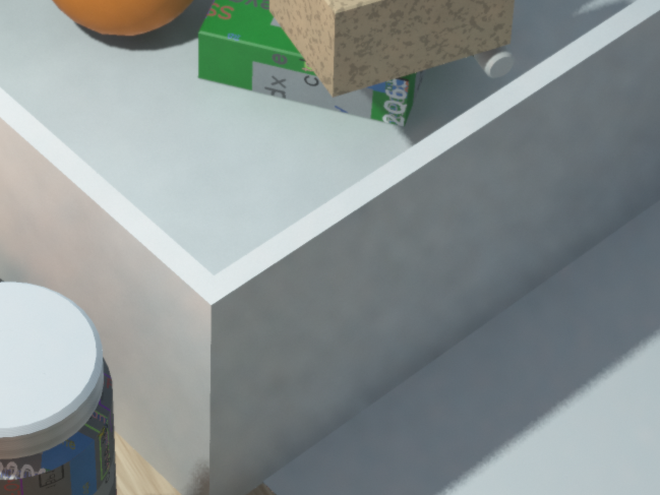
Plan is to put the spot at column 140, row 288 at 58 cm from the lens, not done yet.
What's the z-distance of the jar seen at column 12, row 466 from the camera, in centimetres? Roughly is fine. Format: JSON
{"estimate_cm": 72}

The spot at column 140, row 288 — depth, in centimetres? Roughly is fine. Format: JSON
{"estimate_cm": 78}

